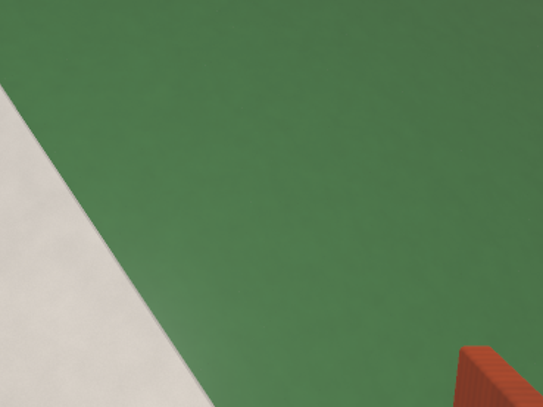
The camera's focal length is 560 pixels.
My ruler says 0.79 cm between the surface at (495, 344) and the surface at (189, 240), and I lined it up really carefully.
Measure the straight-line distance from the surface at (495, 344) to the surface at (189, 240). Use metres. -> It looks closer to 0.79 m, so I'd double-check that 0.79 cm.
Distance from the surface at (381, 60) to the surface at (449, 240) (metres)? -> Somewhere around 0.66 m.
